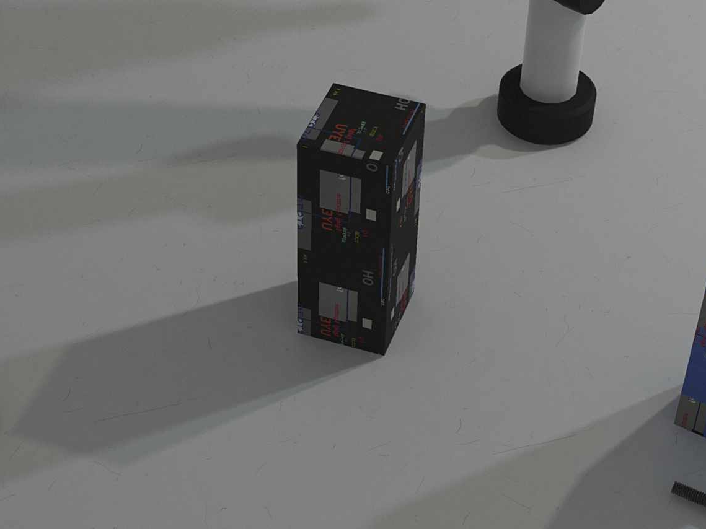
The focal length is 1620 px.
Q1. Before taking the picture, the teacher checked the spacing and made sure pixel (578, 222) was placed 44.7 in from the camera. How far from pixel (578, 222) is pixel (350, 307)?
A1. 8.1 in

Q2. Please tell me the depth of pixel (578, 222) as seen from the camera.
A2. 44.7 in

